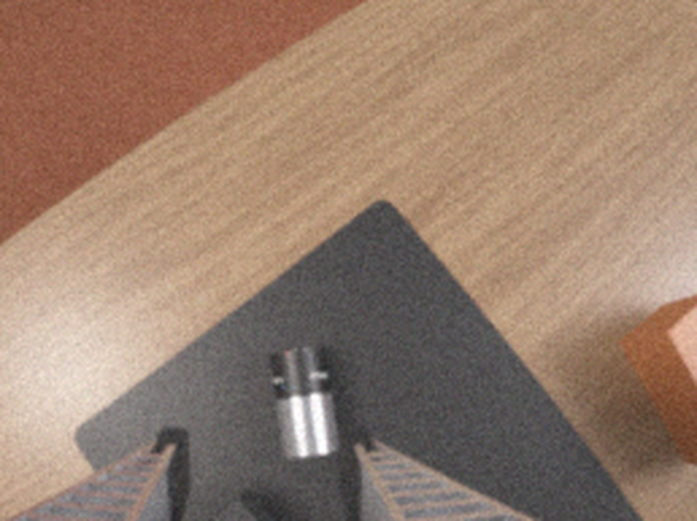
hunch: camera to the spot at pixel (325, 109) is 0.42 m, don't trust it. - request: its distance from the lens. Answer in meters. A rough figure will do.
about 0.4 m
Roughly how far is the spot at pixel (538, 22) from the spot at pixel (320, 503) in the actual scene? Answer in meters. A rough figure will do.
about 0.38 m
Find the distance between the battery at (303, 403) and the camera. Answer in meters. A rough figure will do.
about 0.33 m
